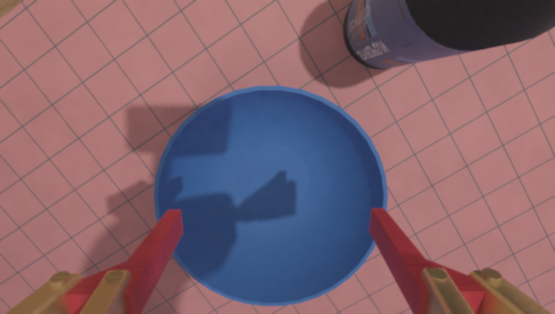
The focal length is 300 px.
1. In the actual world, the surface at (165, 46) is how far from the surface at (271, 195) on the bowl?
approximately 15.7 centimeters
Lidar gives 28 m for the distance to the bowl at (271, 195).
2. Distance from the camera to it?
About 27.6 centimeters, going by the photo. Is 28 m a typo?
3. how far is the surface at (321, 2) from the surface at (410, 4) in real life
approximately 13.1 centimeters
